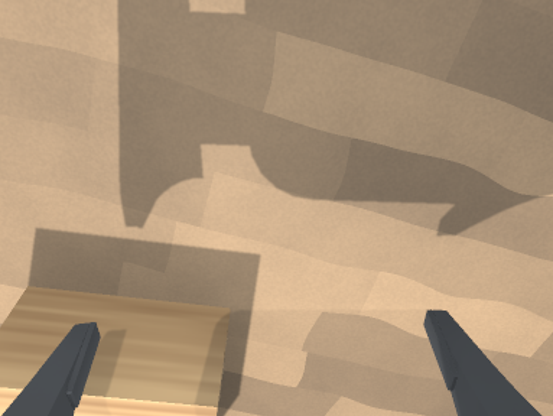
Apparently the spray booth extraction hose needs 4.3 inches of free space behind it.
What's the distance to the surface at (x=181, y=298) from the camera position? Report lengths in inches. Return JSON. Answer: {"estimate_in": 5}
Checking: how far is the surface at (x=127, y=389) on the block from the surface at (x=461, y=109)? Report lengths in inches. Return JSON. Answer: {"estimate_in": 3.6}
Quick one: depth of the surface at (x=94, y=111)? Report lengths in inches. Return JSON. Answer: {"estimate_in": 4}
